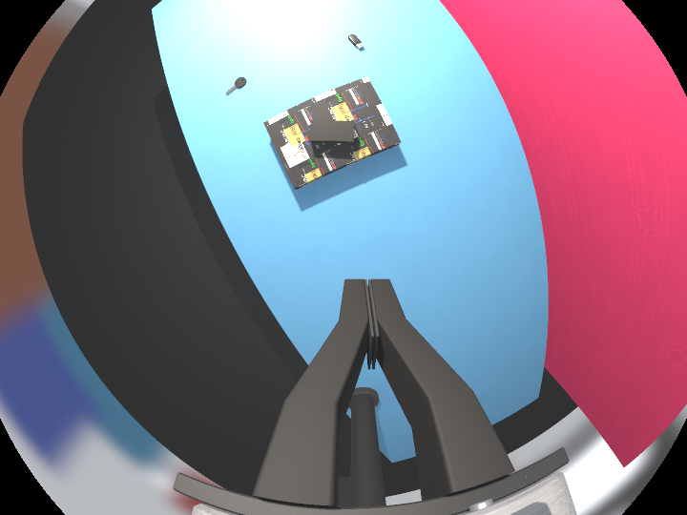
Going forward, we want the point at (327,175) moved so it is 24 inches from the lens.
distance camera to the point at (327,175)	16 inches
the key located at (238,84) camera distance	14 inches
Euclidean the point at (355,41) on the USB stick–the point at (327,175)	11 inches
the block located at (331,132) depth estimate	14 inches
